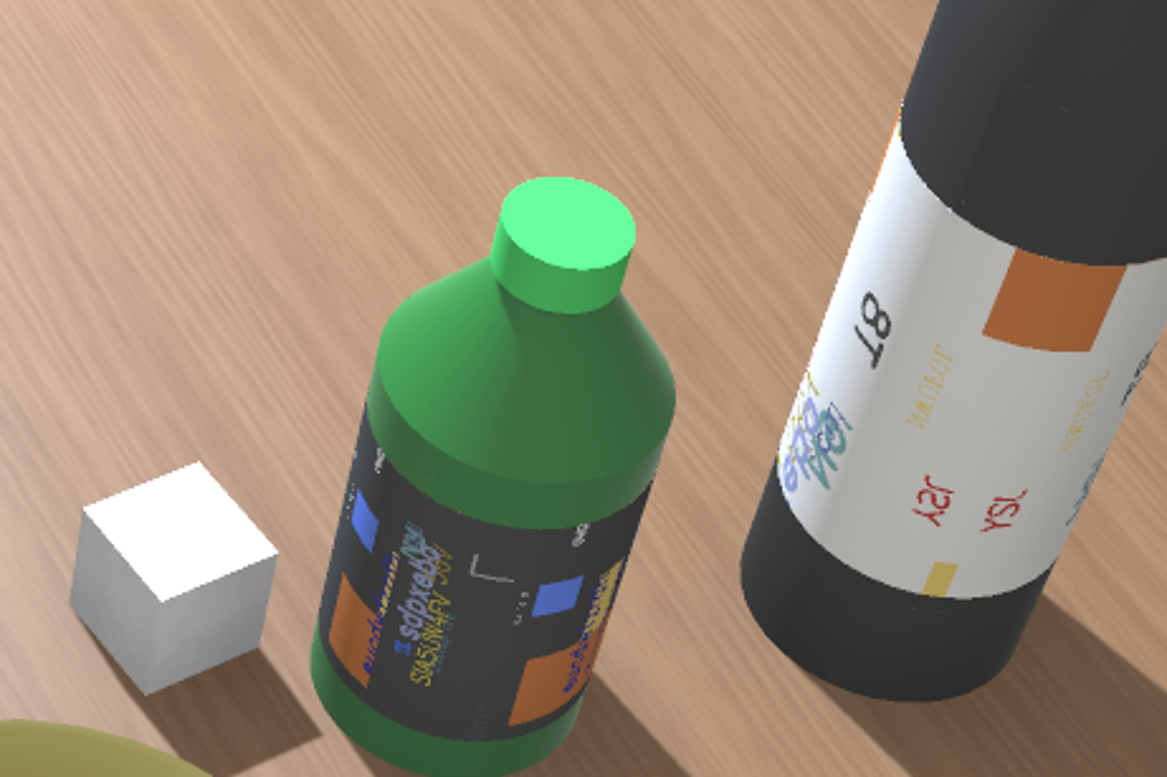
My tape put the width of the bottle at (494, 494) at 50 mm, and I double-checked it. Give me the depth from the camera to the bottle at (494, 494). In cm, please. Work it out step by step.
Real size = 5.0 cm, as given
Edge pixels: (358, 444), (642, 510)
Apparent size = √((642 - 358)² + (510 - 444)²) = 292 px
Focal length ≈ 3440 px
Depth = focal length · real size / apparent size = 3440 · 5.0 / 292 = 58.9 cm
